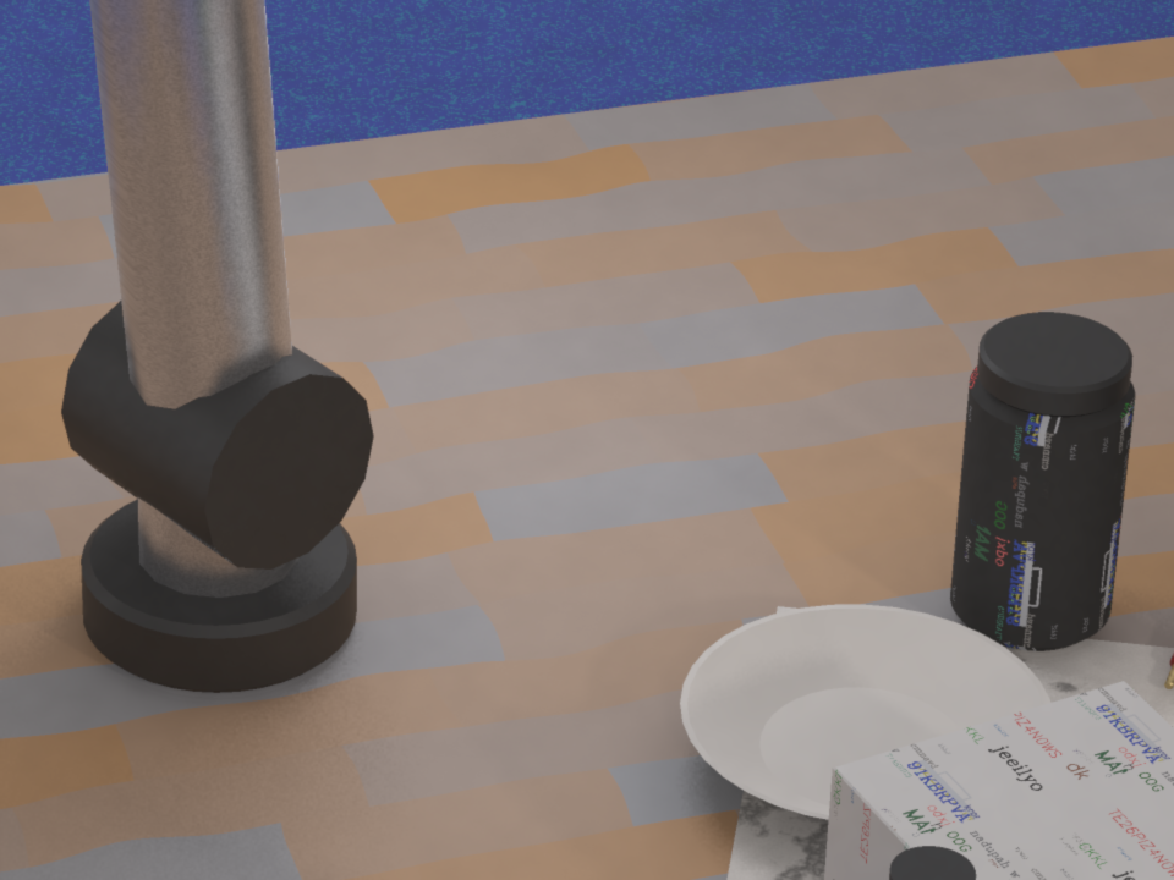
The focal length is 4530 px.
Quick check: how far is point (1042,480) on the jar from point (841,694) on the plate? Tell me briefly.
Just about 0.13 m.
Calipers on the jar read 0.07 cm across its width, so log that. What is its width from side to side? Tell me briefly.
About 0.07 m, going by the photo. Is 0.07 cm a typo?
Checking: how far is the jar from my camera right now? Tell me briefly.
Depth: 1.92 m.
